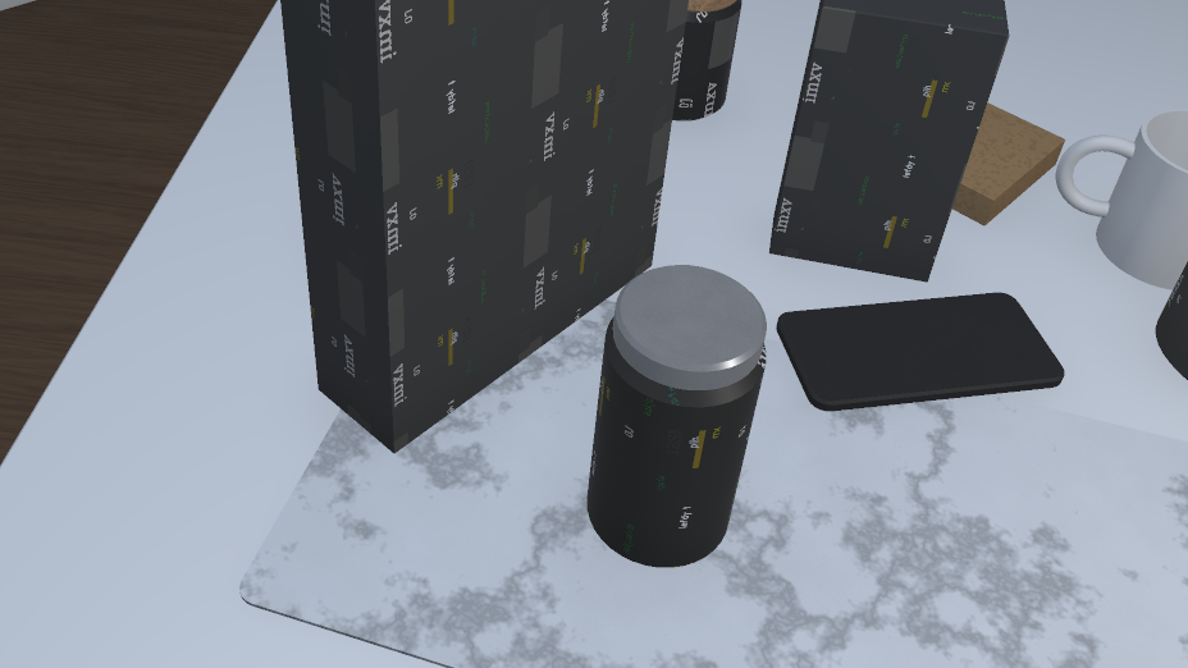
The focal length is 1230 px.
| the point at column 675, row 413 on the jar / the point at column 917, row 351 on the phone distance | 237 millimeters |
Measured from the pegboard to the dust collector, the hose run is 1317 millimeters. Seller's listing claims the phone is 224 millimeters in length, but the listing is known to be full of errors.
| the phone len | 148 millimeters |
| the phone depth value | 682 millimeters |
